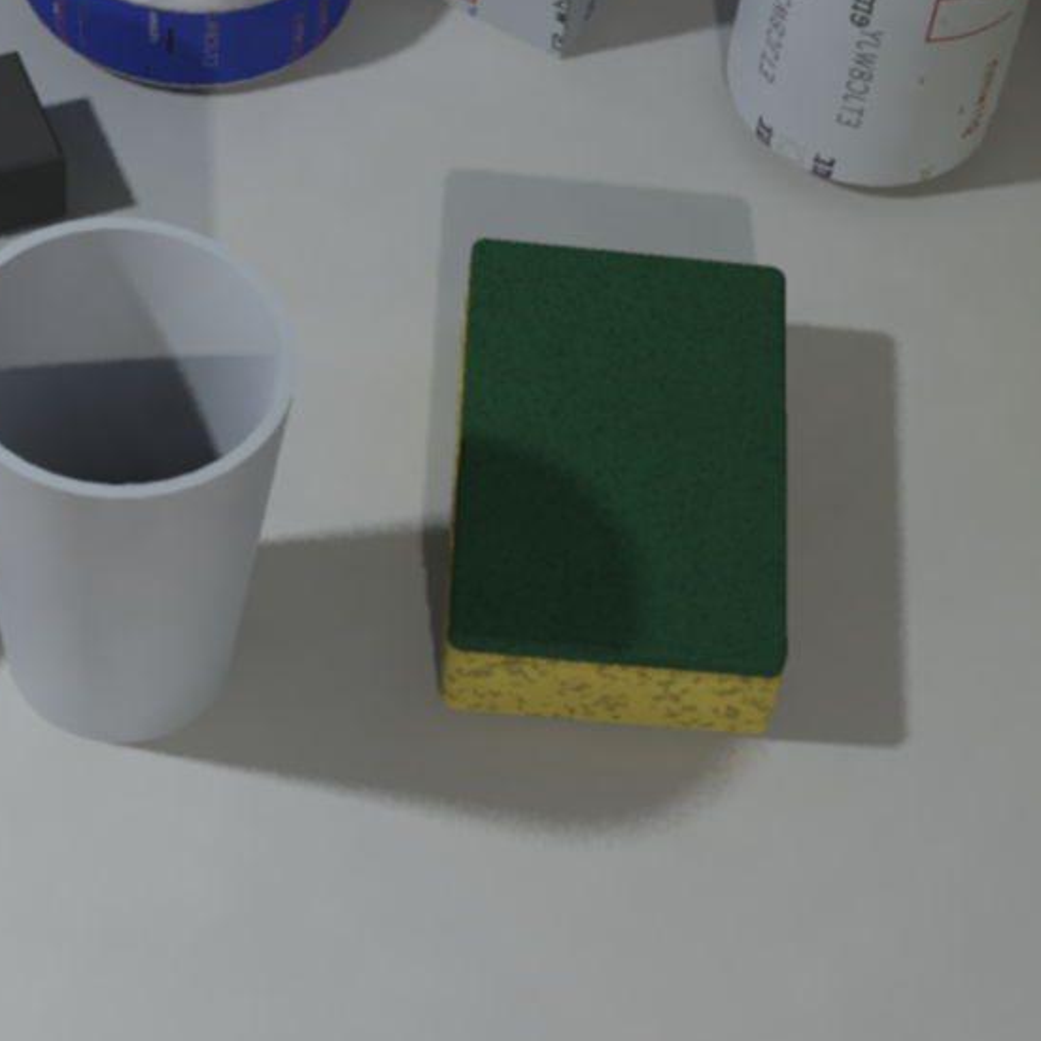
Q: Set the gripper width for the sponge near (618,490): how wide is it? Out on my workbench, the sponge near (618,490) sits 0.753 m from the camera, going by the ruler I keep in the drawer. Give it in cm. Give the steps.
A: Depth = 75.3 cm (your figure)
Edge pixels: (454, 476), (784, 496)
Apparent size = √((784 - 454)² + (496 - 476)²) = 331 px
Focal length ≈ 3490 px
Actual size = depth × apparent size / focal length = 75.3 × 331 / 3490 = 7.1 cm
